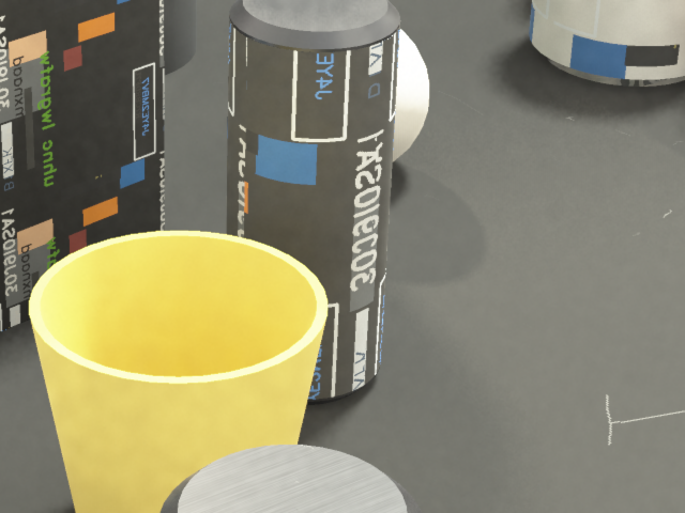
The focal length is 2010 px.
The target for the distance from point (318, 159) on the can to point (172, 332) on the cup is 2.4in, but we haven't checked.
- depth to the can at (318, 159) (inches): 24.3
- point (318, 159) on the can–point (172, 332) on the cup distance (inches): 2.7
